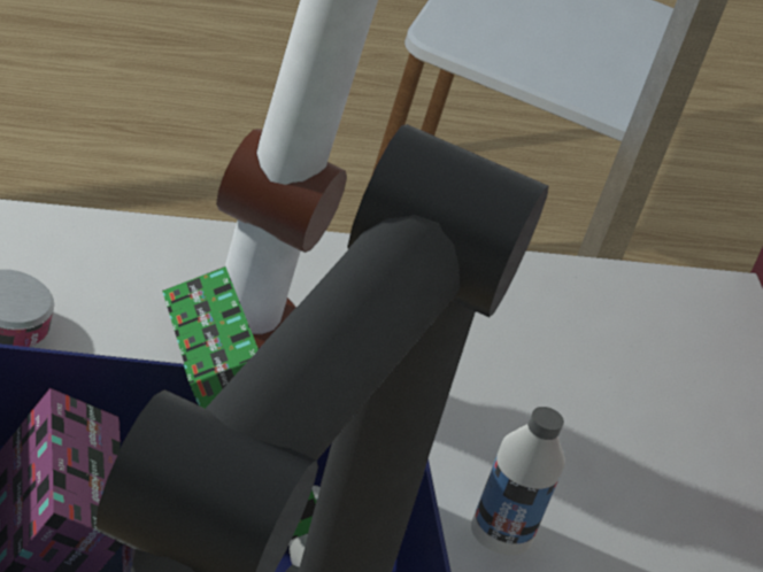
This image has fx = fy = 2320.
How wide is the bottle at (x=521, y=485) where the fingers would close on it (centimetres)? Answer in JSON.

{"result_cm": 6}

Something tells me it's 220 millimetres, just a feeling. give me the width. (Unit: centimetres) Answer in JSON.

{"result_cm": 6}

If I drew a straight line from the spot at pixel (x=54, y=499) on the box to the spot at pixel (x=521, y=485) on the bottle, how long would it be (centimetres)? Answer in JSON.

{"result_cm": 44}

